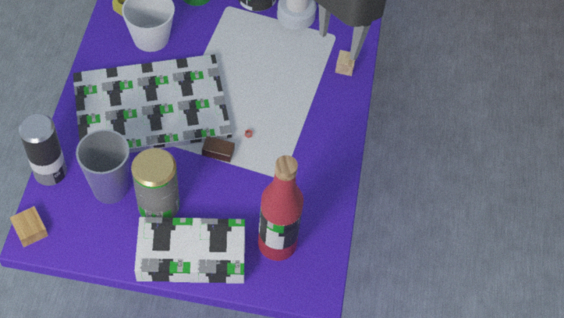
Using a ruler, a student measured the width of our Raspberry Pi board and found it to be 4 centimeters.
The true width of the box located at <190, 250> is 10 centimeters.
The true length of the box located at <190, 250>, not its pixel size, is 16 centimeters.
